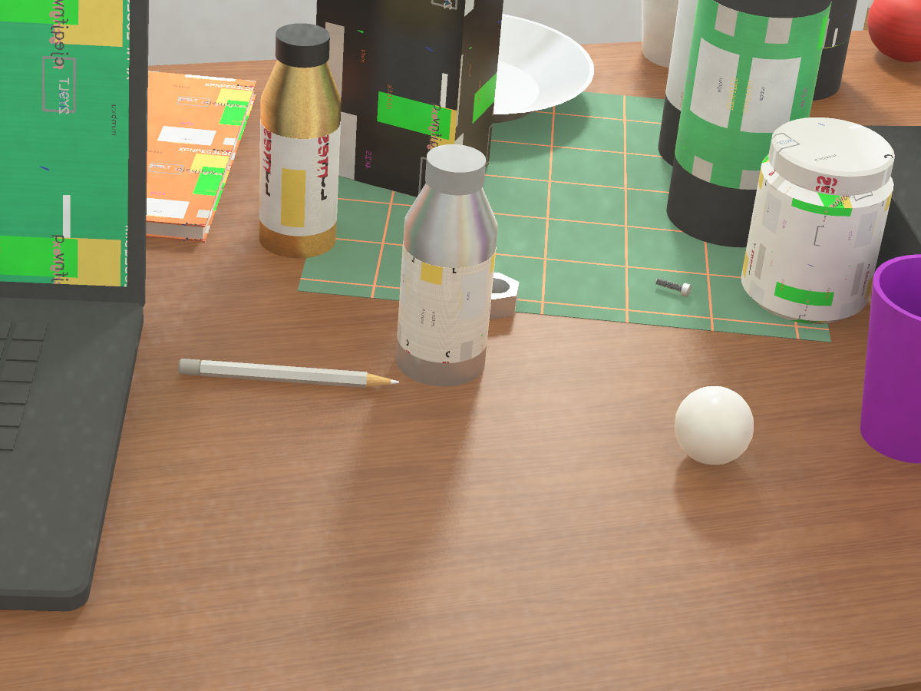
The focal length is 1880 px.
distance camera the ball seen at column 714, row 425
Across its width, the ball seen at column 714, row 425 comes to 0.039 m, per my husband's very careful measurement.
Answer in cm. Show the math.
Actual size = 3.9 cm, as given
Edge pixels: (674, 425), (753, 425)
Apparent size = 753 - 674 = 79 px
Depth = focal length * actual size / apparent size = 1880 * 3.9 / 79 = 92.8 cm
